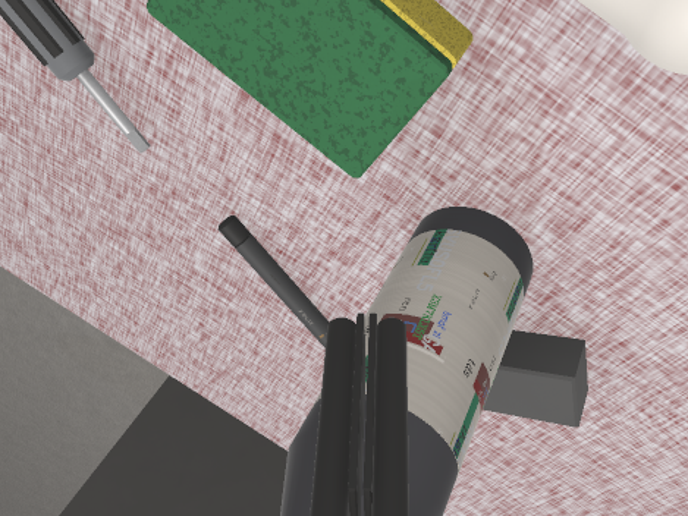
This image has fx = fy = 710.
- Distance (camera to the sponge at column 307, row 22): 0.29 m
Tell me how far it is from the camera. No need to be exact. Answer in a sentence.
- The sponge at column 307, row 22 sits 0.29 m from the camera.
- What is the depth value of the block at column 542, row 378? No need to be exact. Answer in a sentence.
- The camera sees the block at column 542, row 378 at a depth of 0.38 m.
